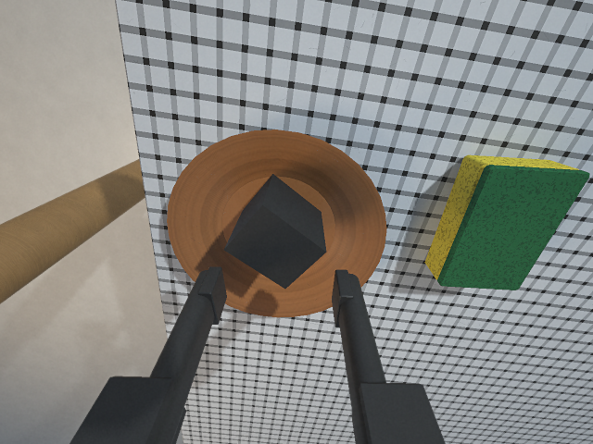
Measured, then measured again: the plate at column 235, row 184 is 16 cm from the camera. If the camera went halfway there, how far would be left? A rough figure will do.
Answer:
8 cm
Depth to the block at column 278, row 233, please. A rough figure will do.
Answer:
~12 cm
